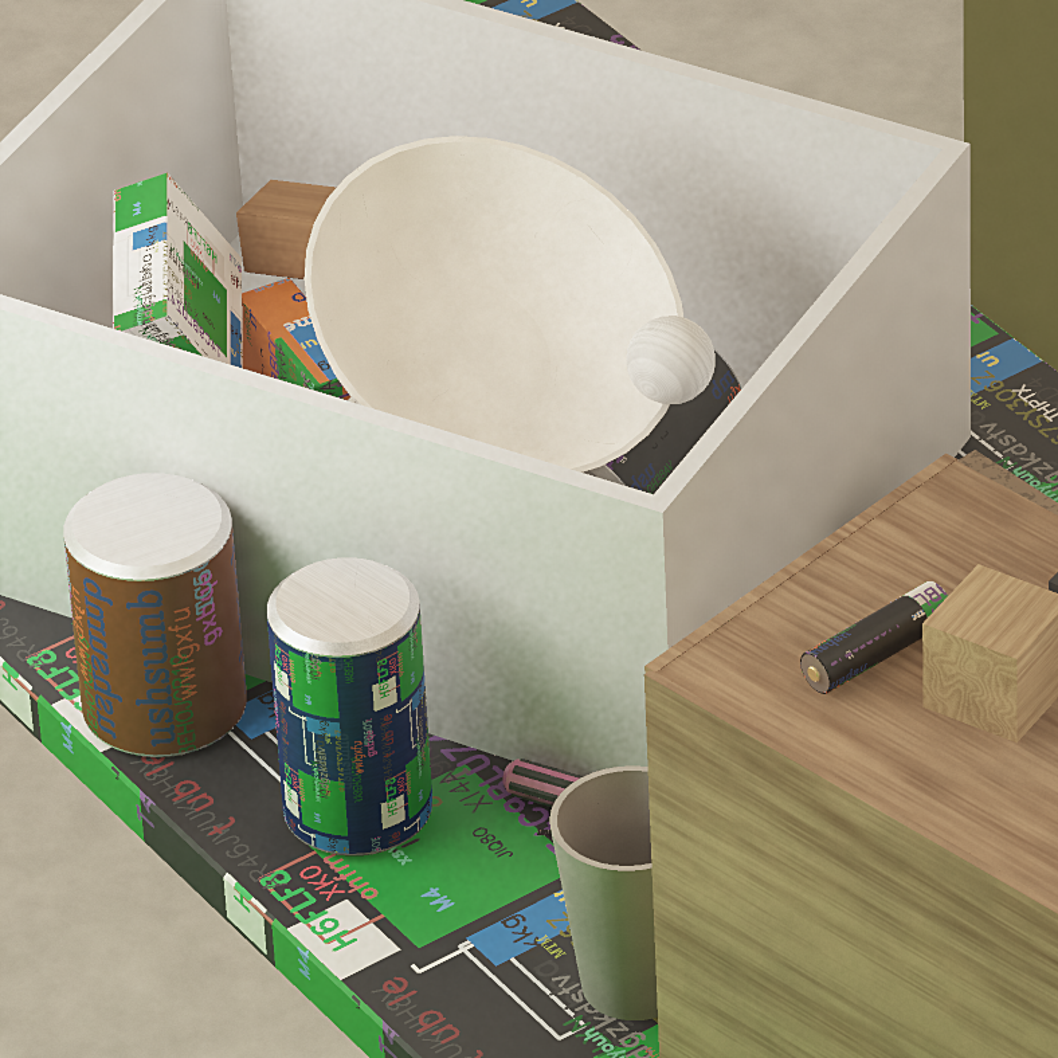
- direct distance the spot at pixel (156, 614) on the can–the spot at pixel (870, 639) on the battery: 0.5 m
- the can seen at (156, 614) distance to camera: 3.2 m
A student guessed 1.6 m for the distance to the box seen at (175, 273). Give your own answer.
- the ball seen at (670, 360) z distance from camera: 3.2 m
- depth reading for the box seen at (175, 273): 3.3 m
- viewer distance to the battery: 2.8 m
